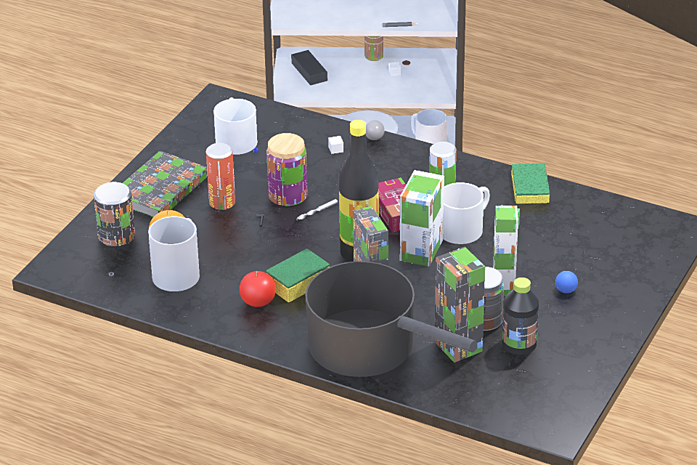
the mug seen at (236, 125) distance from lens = 4.47 m
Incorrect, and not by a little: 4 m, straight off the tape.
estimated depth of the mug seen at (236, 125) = 4 m
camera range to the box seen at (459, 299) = 3.48 m
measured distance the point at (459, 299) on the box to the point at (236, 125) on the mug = 0.72 m
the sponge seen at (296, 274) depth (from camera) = 3.69 m
